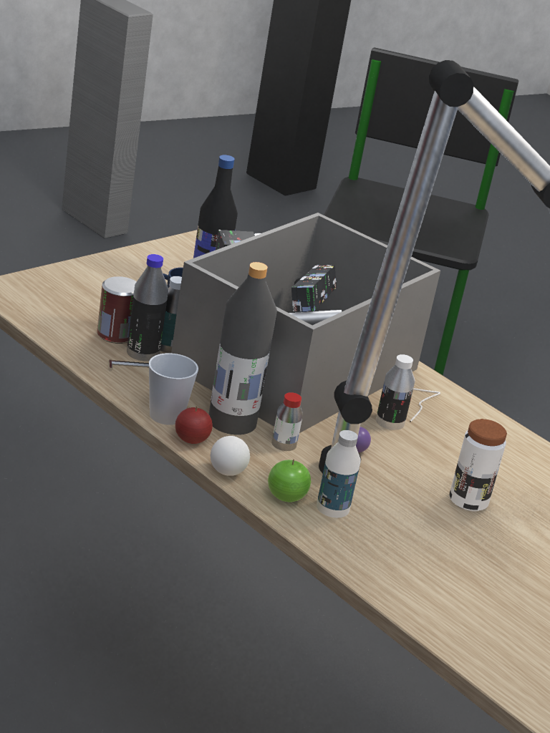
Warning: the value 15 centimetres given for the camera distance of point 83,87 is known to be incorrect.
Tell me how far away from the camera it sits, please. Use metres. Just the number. 4.53
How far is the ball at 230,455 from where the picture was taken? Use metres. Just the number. 2.37
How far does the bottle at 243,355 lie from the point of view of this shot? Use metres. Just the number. 2.44
